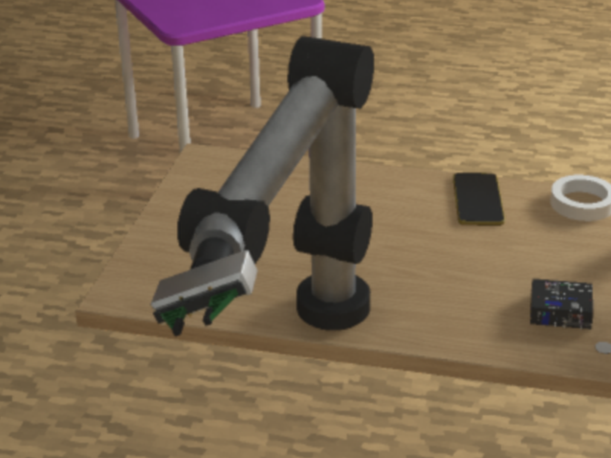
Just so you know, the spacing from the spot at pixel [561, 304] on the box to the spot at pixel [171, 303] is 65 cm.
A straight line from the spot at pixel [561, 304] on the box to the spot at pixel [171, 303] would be 65 cm long.
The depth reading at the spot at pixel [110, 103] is 378 cm.
